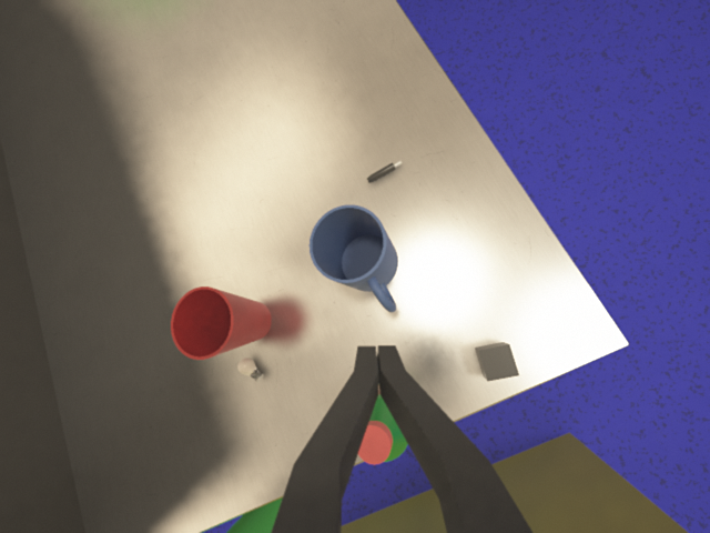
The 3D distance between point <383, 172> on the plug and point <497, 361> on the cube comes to 26.2 cm.
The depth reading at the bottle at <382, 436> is 26.4 cm.
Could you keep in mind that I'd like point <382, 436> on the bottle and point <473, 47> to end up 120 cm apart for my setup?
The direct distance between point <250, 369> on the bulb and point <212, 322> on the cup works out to 7.7 cm.
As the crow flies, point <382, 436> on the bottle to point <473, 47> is 126.6 cm.
